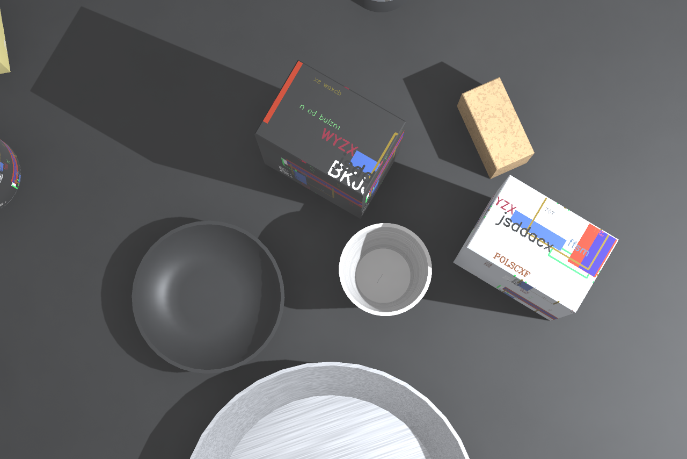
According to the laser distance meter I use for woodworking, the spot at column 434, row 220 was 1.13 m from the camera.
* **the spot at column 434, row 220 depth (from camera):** 1.13 m.
